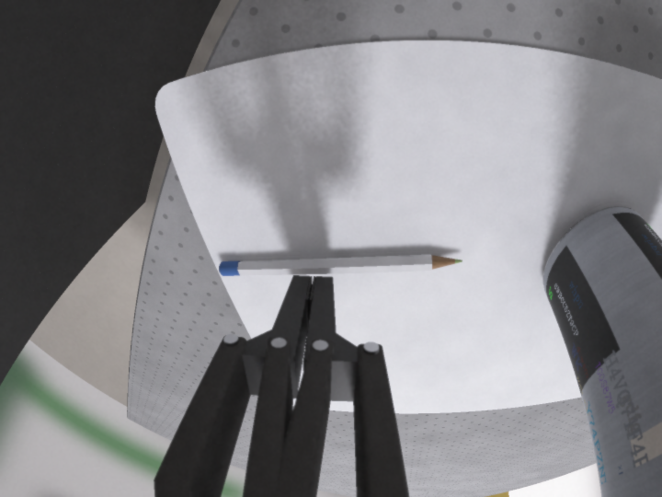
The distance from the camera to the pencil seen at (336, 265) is 14 centimetres.
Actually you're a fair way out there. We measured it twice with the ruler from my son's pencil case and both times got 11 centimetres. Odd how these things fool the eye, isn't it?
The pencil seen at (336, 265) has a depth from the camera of 11 centimetres.
